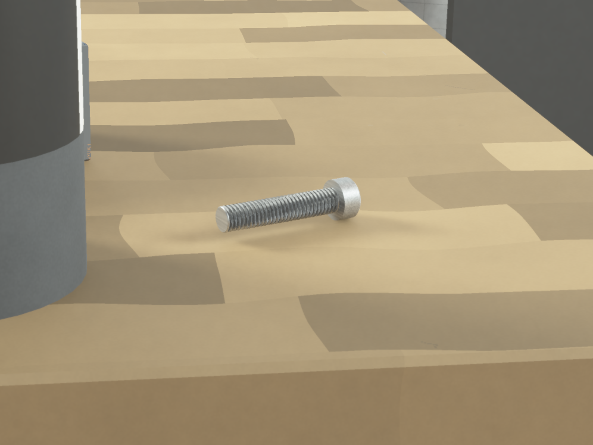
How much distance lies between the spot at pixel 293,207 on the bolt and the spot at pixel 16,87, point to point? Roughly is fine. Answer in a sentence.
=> The Euclidean distance from the spot at pixel 293,207 on the bolt to the spot at pixel 16,87 measures 11 cm.
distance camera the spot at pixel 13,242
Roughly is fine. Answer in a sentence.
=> The depth at the spot at pixel 13,242 is 35 cm.
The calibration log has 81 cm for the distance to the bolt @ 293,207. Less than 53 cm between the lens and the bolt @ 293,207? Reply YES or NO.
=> NO.
